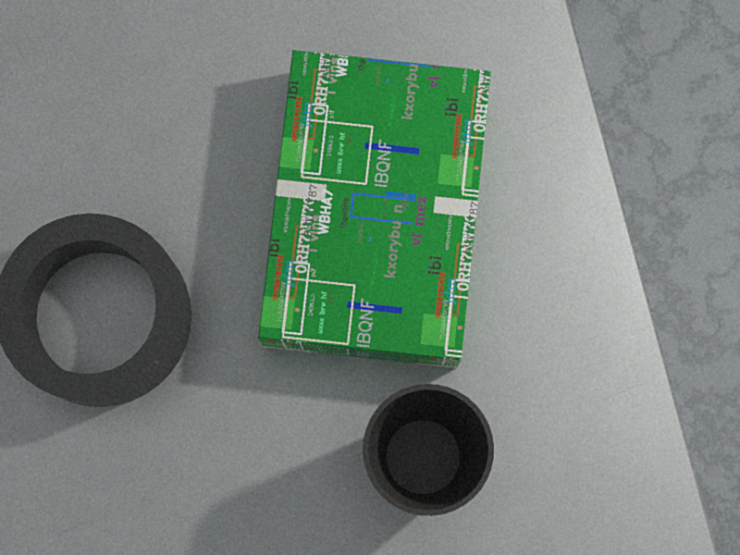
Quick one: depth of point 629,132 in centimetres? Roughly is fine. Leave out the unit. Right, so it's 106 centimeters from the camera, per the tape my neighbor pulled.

106

